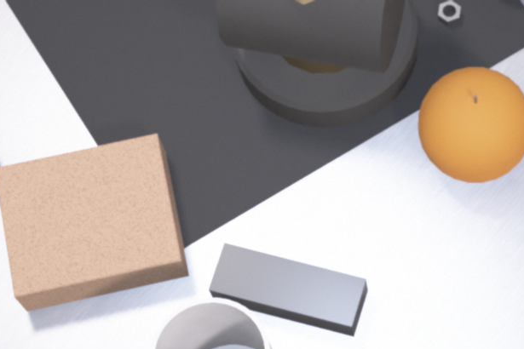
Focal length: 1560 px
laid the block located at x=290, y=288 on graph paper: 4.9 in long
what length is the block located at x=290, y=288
The longest visible dimension of the block located at x=290, y=288 is 4.9 in.
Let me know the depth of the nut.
The camera sees the nut at a depth of 53.9 in.
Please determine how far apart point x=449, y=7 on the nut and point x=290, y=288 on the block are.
Between point x=449, y=7 on the nut and point x=290, y=288 on the block, the distance is 11.7 in.
